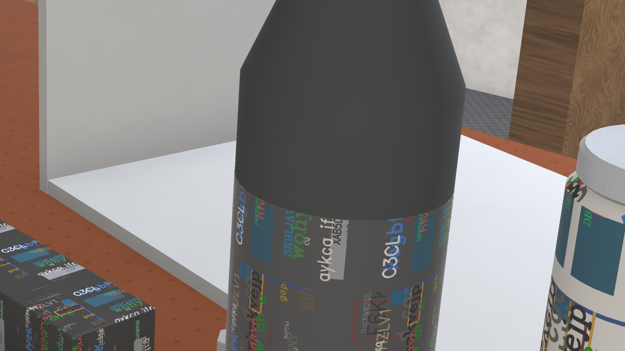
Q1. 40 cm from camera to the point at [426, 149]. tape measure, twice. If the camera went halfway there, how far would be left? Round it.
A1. 20 cm

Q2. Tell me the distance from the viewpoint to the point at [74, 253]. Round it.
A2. approximately 71 cm

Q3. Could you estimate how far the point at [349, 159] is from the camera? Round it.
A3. approximately 39 cm

